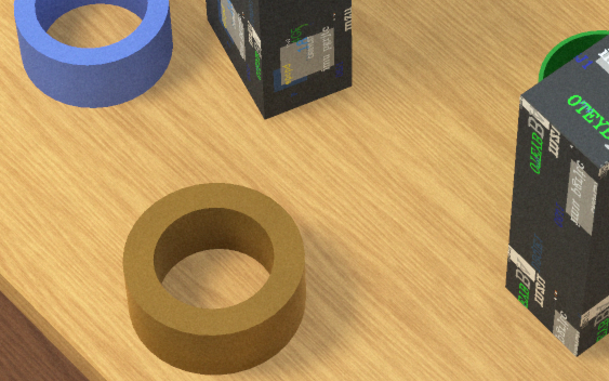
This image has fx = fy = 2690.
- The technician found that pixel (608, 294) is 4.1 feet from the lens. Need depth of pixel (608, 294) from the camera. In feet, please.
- 4.1 feet
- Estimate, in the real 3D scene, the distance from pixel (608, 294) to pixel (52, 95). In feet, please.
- 1 foot
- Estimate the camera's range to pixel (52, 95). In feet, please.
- 4.5 feet
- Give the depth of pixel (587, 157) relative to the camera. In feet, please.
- 3.8 feet
